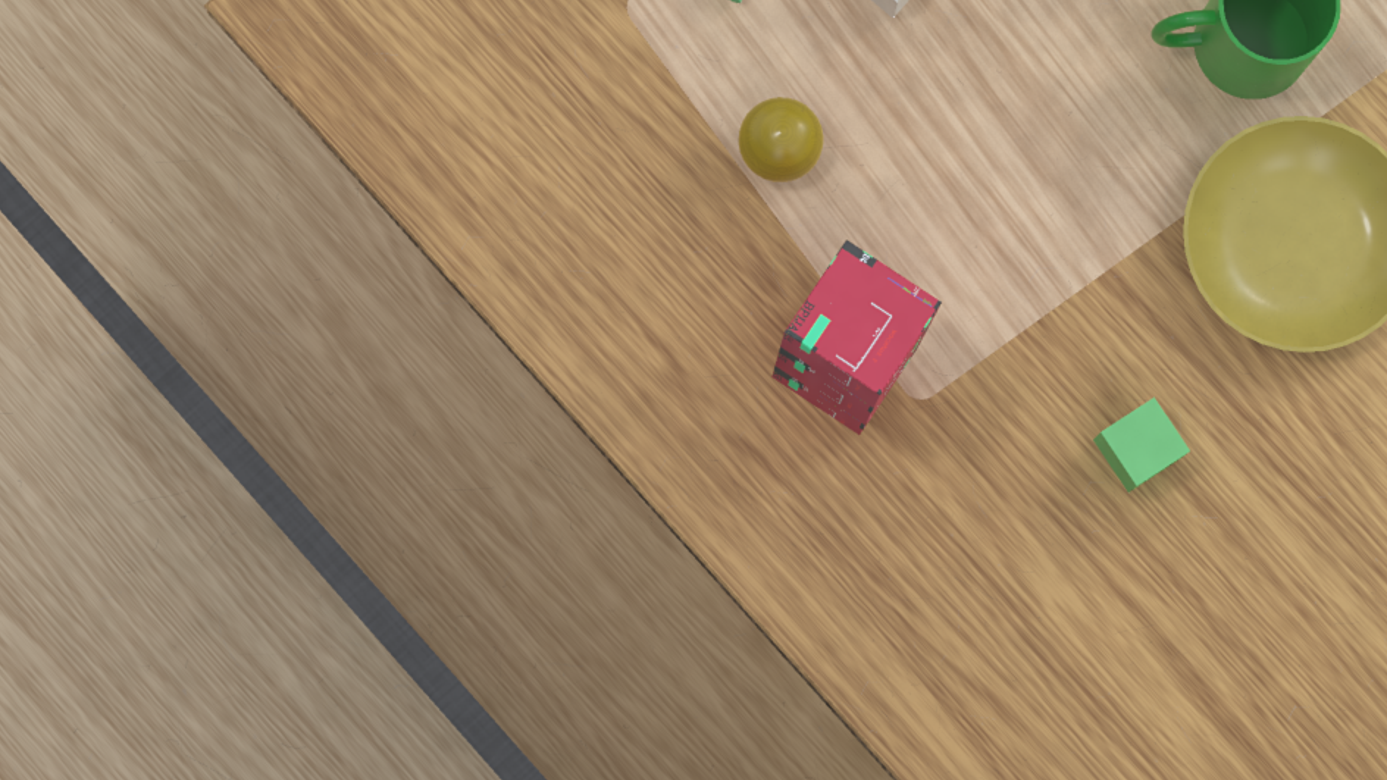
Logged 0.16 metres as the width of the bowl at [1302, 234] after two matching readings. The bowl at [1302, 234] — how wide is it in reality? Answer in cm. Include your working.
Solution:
Physical size = 16.0 cm (from the question)
No estimate is needed, so the answer is 16.0 cm.
